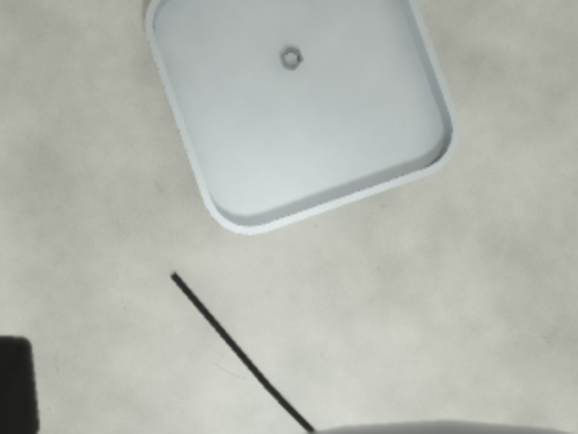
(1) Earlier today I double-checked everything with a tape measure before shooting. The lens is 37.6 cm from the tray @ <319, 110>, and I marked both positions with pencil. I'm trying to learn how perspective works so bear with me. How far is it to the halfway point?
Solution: 18.8 cm.
